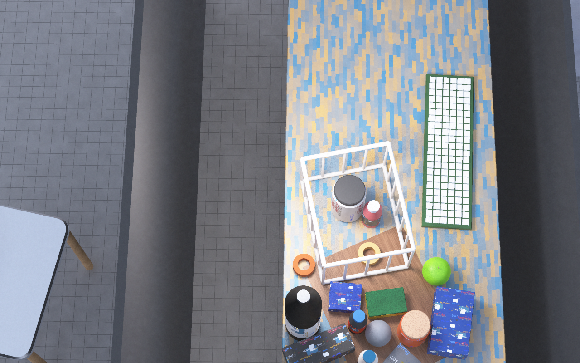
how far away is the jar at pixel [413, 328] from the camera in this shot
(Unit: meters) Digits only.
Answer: 2.7
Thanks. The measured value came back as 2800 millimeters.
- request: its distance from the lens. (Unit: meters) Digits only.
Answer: 2.8
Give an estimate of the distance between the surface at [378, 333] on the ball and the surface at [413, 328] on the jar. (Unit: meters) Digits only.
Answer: 0.1
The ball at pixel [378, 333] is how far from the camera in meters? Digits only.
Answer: 2.84
